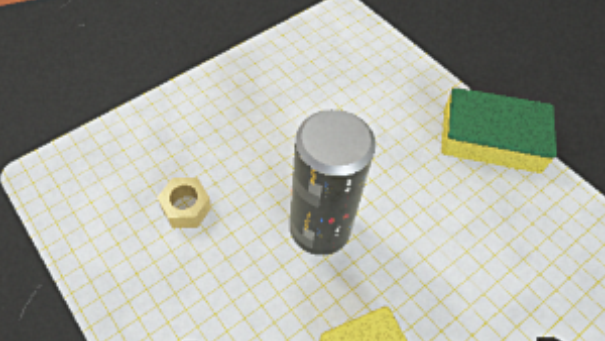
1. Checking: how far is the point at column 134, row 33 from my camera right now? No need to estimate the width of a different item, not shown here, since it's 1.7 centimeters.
57.9 centimeters
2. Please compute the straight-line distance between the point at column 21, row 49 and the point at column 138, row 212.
25.1 centimeters
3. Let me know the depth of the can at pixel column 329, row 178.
34.4 centimeters
